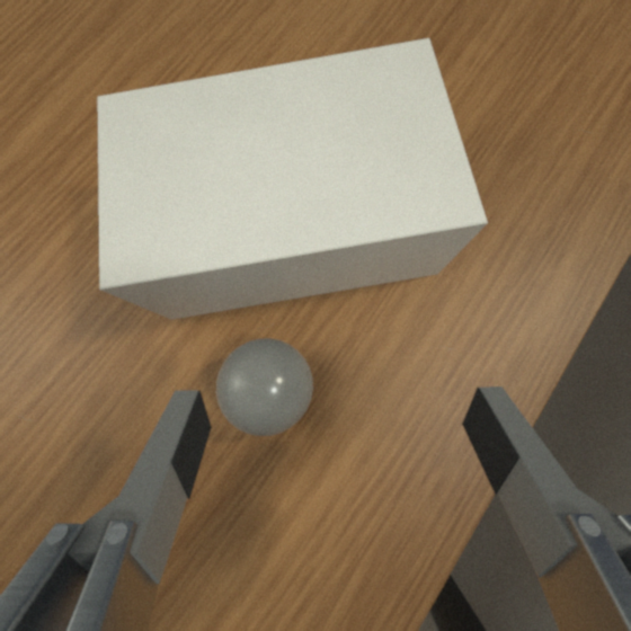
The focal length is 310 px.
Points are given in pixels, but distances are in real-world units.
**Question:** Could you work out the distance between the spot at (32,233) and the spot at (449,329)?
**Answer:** about 0.387 meters

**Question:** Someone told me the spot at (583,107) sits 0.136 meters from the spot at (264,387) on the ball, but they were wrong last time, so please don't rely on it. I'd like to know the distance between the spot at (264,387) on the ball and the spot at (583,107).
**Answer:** about 0.387 meters

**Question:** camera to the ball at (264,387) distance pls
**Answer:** about 0.189 meters

